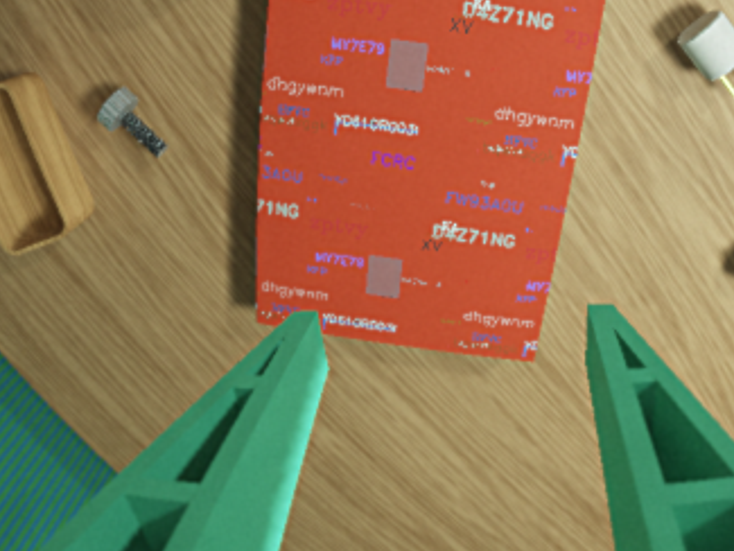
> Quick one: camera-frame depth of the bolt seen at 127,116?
34.9 cm
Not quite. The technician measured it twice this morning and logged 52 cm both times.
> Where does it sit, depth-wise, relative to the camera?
52 cm
